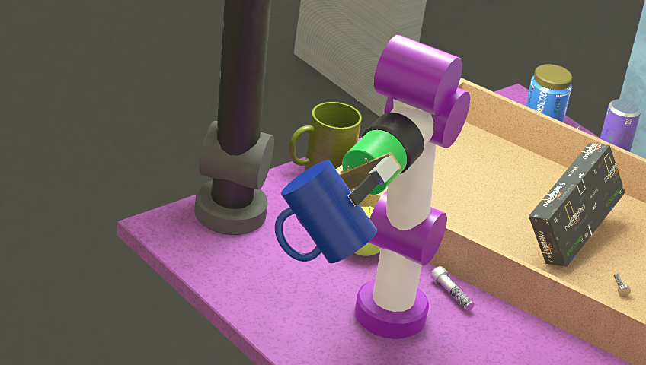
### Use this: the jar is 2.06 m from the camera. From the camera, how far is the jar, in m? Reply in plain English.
The jar has a depth from the camera of 2.06 m.

